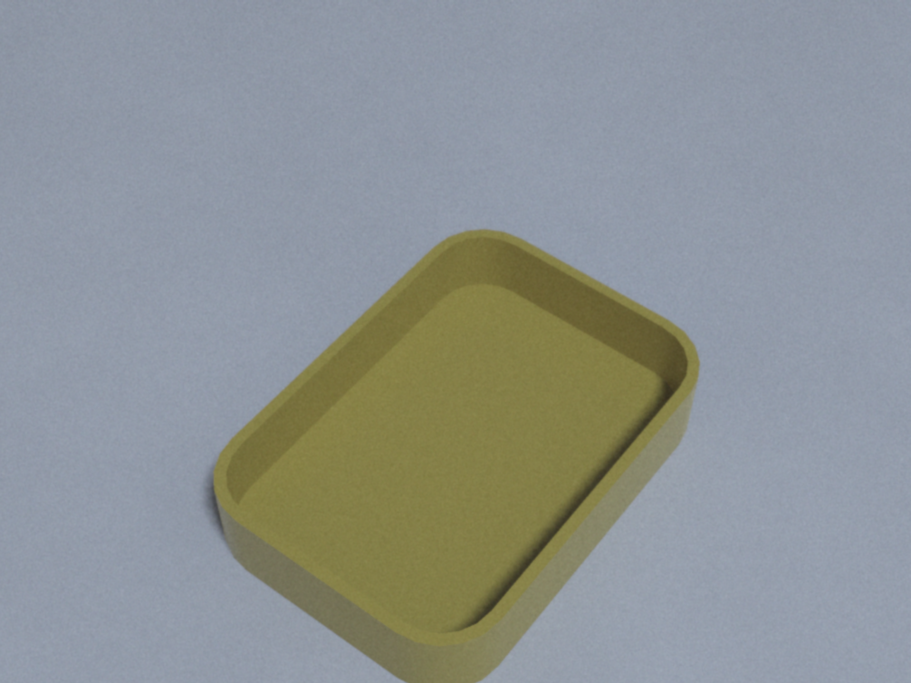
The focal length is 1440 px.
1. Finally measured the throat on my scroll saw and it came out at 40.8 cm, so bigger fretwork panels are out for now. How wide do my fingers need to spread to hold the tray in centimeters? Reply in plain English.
The true width of the tray is 9.2 cm.
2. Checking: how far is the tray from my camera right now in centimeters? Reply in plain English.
In camera coordinates, the tray has a depth of 29.4 cm.
